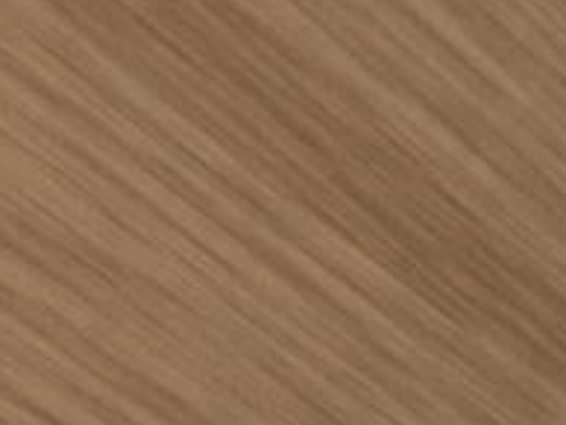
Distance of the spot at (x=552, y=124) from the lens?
9.4 cm.
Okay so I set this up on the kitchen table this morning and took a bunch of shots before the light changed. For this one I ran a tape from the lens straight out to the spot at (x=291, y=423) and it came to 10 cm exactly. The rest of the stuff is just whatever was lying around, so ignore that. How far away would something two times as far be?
20 cm.
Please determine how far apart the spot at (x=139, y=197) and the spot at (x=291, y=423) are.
3.7 cm.
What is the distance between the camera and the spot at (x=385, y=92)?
8.8 cm.
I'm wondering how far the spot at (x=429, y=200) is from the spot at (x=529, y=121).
1.3 cm.
